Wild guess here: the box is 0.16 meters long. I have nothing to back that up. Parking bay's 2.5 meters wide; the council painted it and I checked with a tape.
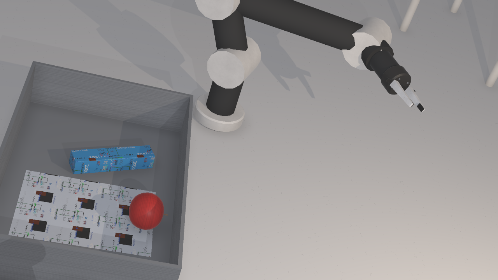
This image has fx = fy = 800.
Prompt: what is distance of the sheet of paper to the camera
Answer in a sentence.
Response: I'd say 1.75 meters.

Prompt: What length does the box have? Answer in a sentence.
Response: I'd say 0.2 meters.

